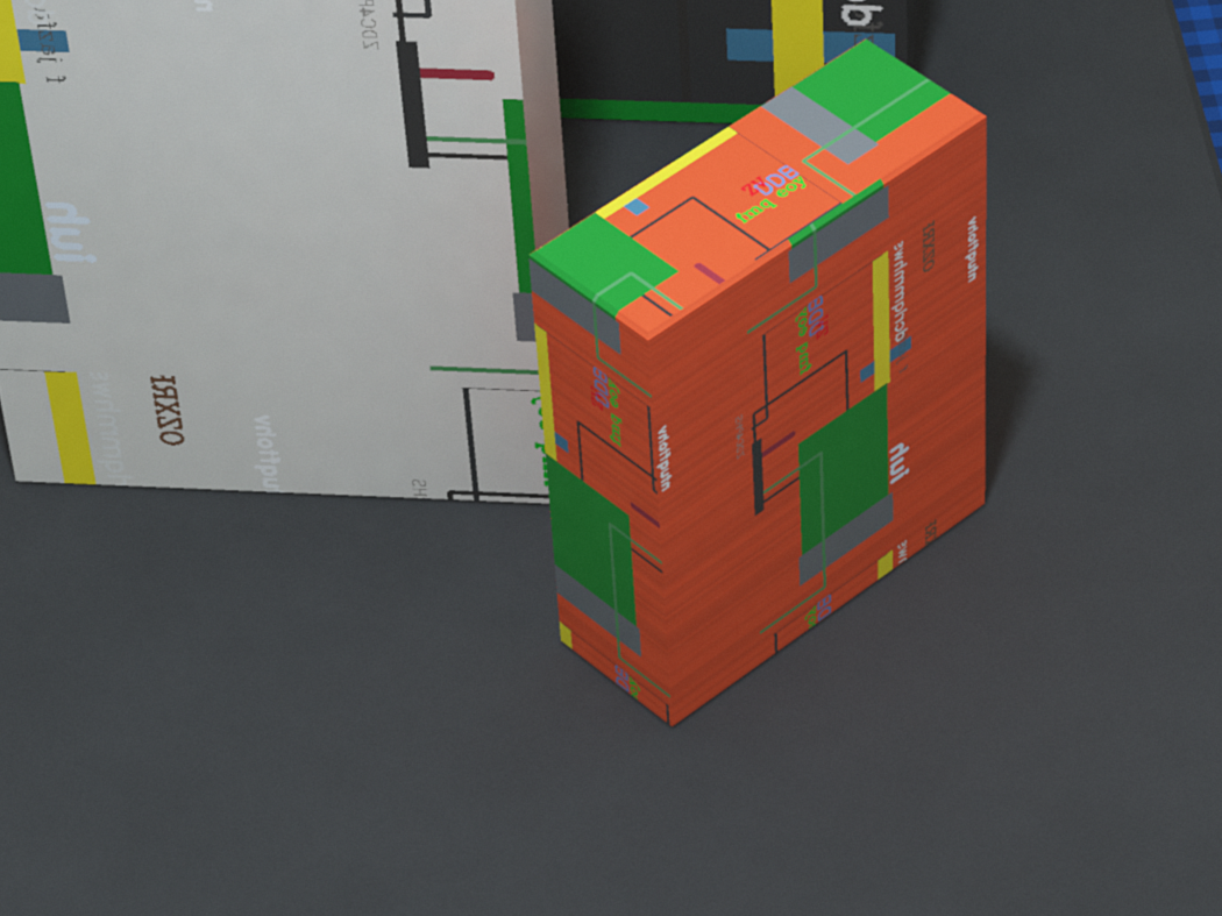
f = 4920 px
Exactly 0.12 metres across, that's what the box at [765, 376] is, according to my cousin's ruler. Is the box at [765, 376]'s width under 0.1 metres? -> no
